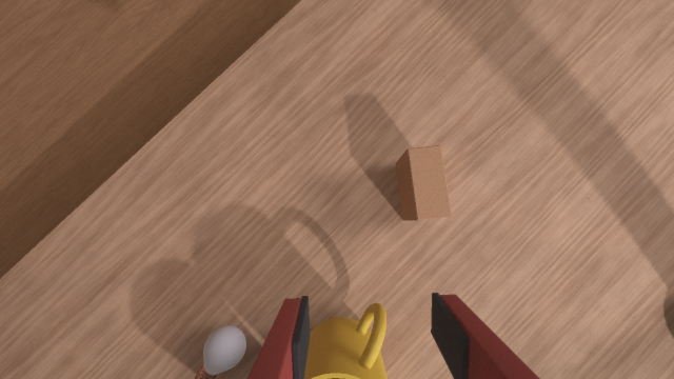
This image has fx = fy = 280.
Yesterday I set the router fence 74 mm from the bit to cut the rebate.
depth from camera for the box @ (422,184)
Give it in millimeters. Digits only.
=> 242
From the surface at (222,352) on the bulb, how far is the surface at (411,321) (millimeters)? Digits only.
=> 184
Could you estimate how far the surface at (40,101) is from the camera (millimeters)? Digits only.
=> 397
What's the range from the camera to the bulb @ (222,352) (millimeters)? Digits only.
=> 258
